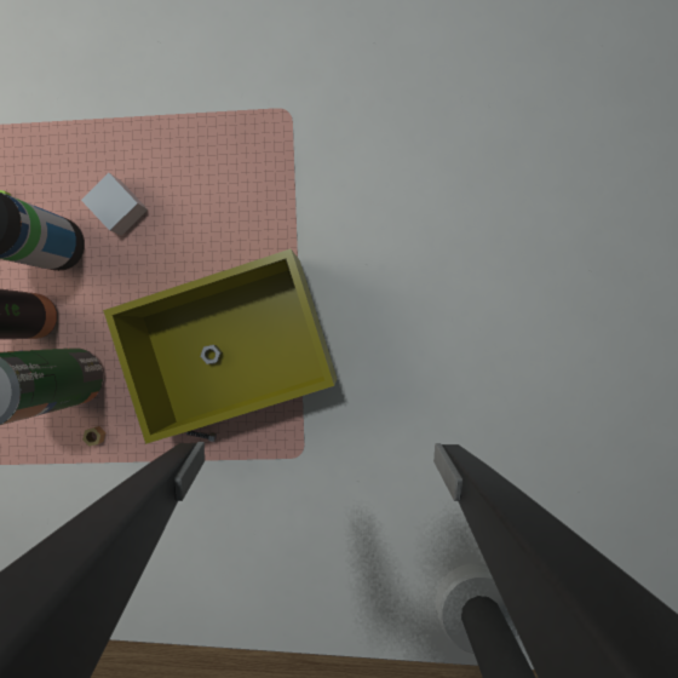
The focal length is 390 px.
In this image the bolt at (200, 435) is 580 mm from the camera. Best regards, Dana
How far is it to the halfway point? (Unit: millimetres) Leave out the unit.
290
